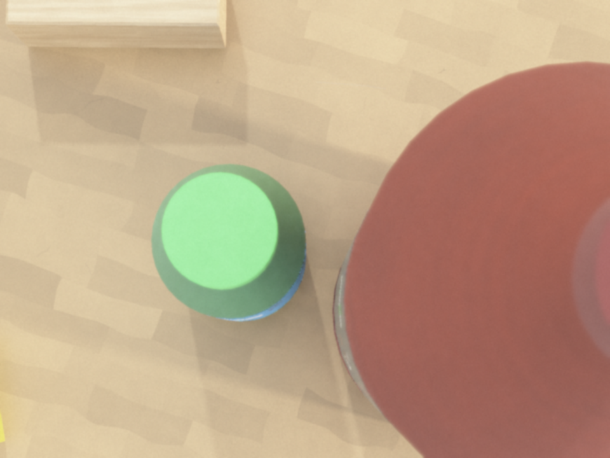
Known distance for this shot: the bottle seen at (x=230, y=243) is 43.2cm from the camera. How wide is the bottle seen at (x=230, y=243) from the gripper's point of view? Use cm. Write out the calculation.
Depth ≈ 43.2 cm, as given
Endpoints: (151, 242), (305, 242)
Span in pixels = 305 − 151 = 154 px
Focal length ≈ 1380 px
Actual span = depth × span in pixels / focal length = 43.2 × 154 / 1380 = 4.8 cm
